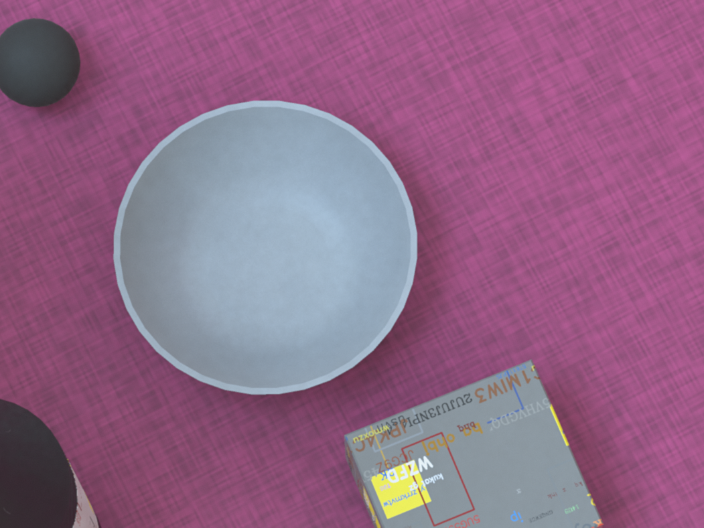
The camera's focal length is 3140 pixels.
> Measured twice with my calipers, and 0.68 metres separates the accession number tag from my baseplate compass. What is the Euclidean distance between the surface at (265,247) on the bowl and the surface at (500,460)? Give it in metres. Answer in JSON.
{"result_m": 0.17}
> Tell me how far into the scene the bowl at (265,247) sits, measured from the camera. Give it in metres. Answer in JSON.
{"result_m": 1.51}
